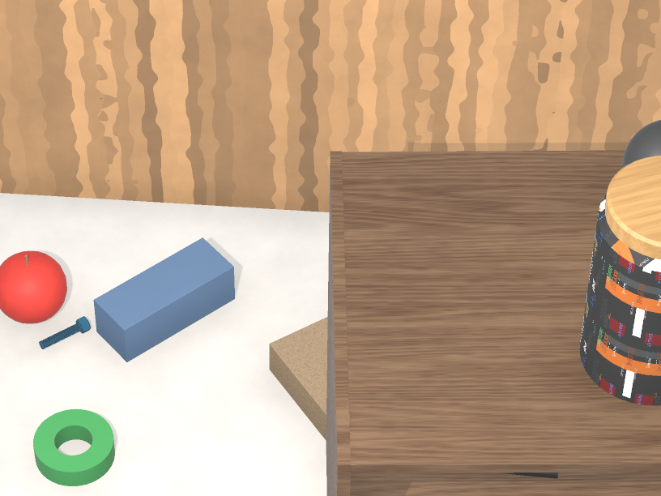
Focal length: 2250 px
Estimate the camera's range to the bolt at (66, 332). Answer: It's roughly 1.96m from the lens.
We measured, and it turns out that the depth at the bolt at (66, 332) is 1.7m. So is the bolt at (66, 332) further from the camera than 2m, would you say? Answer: No
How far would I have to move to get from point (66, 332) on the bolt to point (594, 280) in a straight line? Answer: I get 0.57m.
